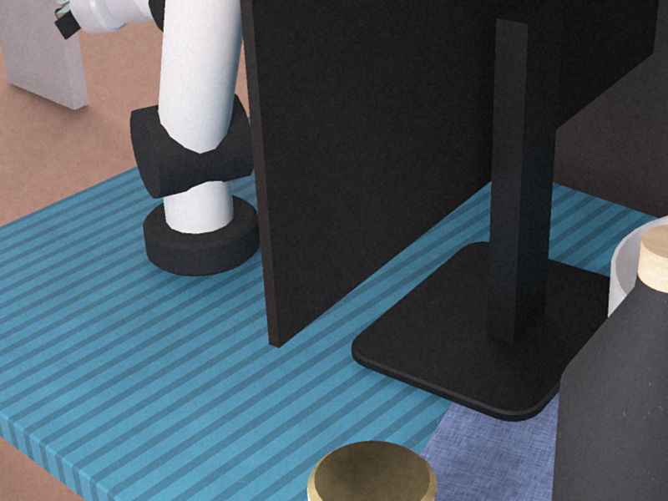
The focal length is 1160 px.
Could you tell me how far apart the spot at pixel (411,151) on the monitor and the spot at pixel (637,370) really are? About 31.8 cm
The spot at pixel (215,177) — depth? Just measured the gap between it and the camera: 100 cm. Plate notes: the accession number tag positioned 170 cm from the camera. 100 cm
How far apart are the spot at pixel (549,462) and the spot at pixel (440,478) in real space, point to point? About 7.7 cm
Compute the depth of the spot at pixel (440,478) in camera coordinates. About 78.5 cm
